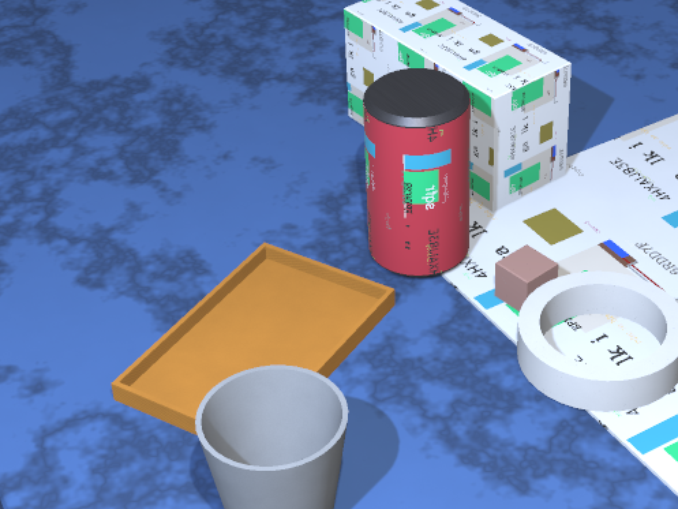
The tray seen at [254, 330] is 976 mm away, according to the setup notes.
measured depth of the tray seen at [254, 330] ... 976 mm
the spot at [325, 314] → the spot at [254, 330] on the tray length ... 46 mm
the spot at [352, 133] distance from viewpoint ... 1154 mm
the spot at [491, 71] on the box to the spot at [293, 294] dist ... 198 mm
